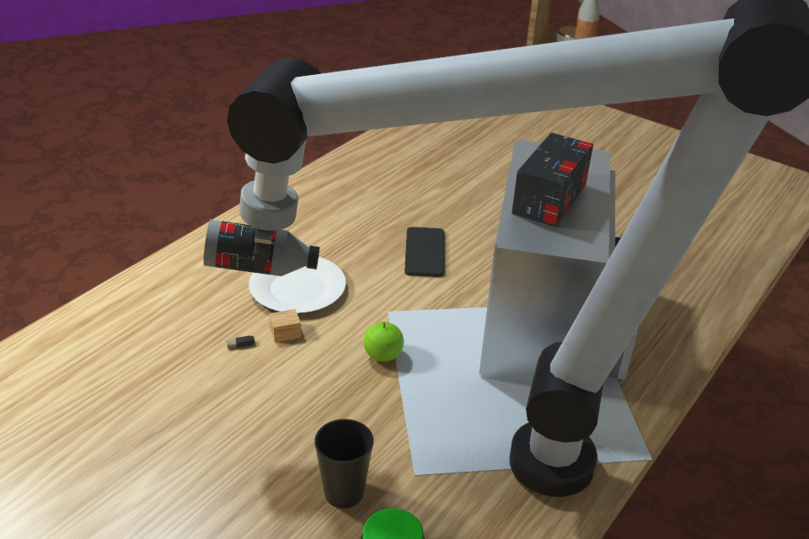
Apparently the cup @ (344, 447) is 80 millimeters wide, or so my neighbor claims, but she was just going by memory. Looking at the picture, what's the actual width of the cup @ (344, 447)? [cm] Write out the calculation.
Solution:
Depth ≈ 112.1 cm
Edges: (320, 468), (370, 458)
Apparent span = √((370 - 320)² + (468 - 458)²) = 51 px
Focal length ≈ 900 px
Real span = depth · apparent span / focal length = 112.1 · 51 / 900 = 6.4 cm
